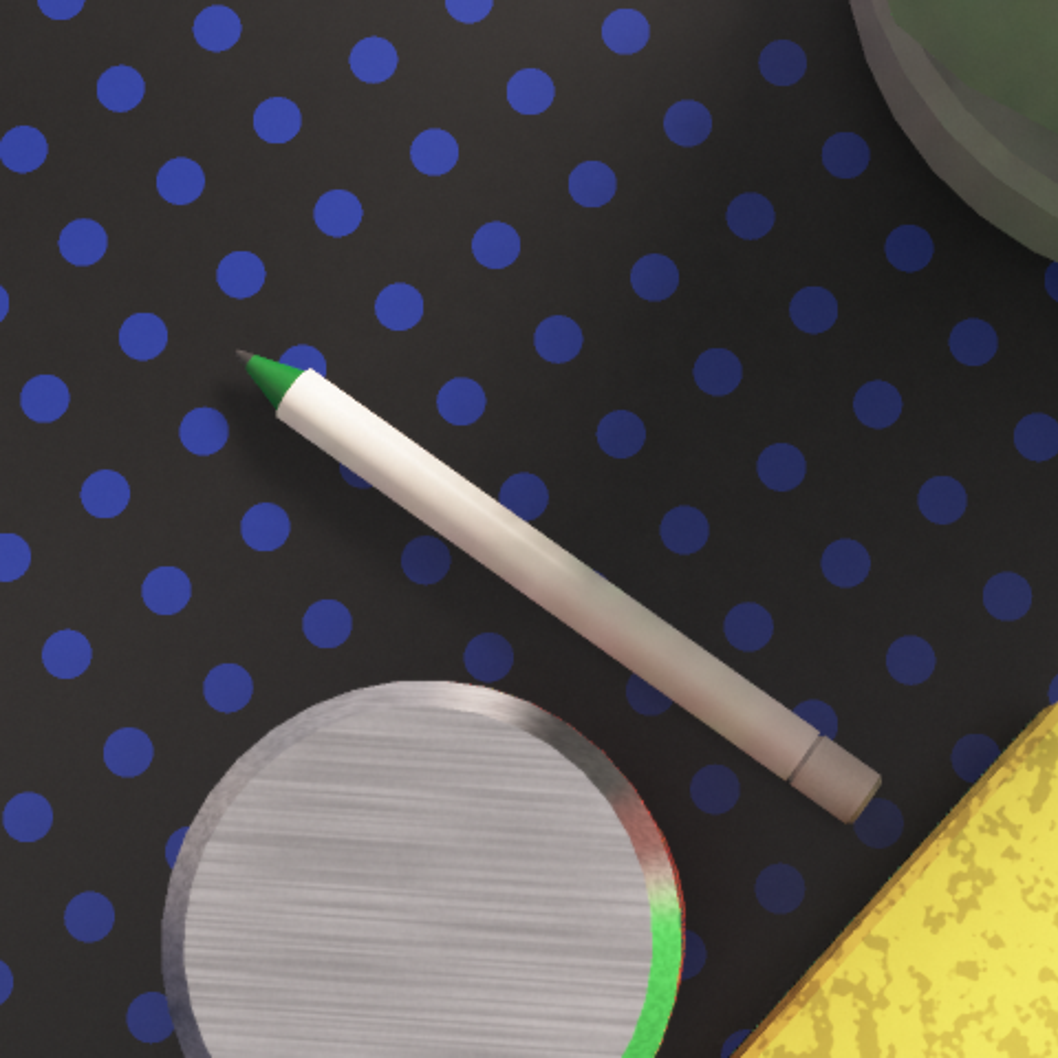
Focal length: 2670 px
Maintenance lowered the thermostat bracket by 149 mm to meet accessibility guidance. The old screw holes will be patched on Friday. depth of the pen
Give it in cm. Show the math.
Actual size ≈ 1.0 cm
Edge pixels: (536, 599), (569, 553)
Size in the image = √((569 − 536)² + (599 − 553)²) = 57 px
Depth = focal length × actual size ÷ size in the image = 2670 × 1.0 ÷ 57 = 46.8 cm
